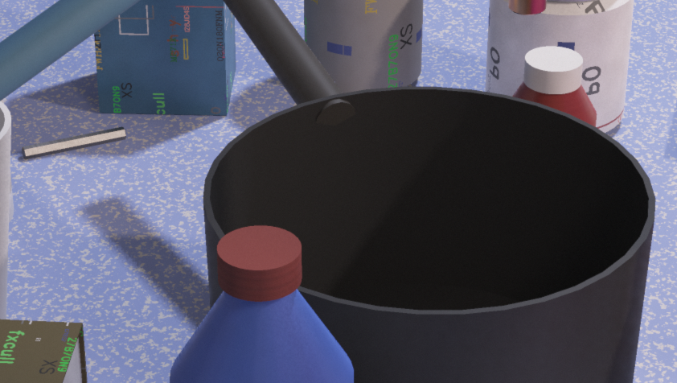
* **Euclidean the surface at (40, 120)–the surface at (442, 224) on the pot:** 300 mm
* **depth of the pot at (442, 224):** 953 mm
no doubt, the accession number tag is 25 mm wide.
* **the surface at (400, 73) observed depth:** 1152 mm
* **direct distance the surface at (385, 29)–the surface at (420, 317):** 410 mm
